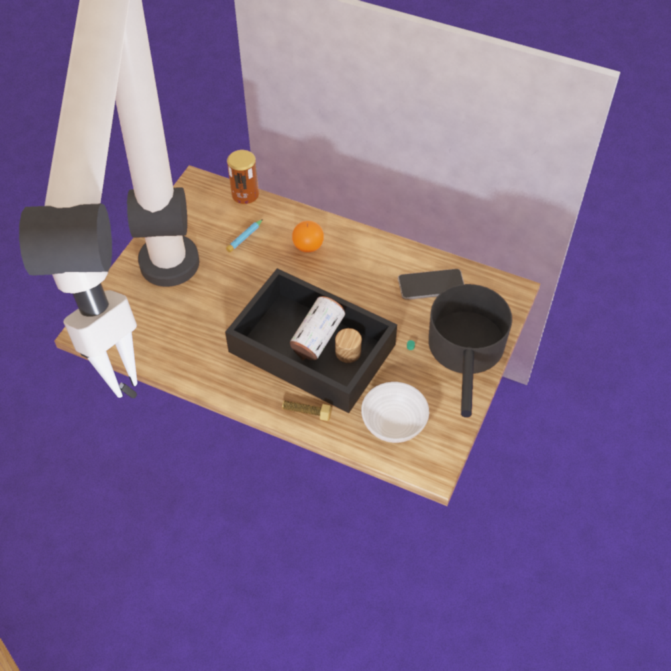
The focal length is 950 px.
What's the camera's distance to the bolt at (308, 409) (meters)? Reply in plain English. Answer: Maybe 1.93m.
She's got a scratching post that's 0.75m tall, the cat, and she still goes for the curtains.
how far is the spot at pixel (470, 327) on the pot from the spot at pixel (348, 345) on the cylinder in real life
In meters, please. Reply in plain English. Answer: Roughly 0.28m.
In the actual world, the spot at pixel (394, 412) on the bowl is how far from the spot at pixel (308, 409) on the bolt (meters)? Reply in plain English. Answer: That's roughly 0.18m.
